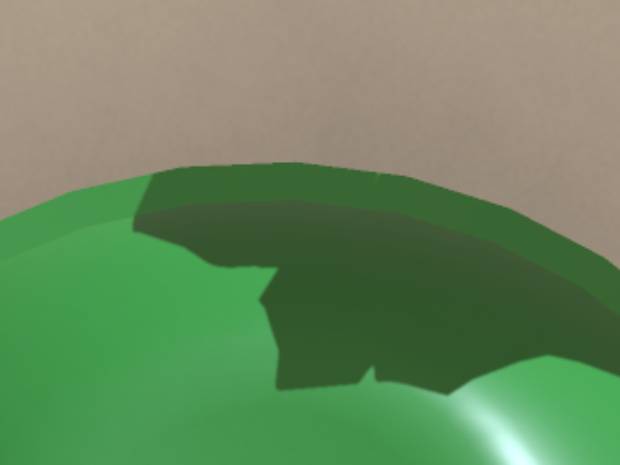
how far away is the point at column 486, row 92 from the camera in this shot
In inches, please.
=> 4.8 in
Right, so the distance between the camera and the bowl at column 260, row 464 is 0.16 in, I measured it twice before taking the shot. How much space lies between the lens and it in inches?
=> That 0.16 in doesn't fit this picture. I'd estimate 5 in.
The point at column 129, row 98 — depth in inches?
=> 4.8 in
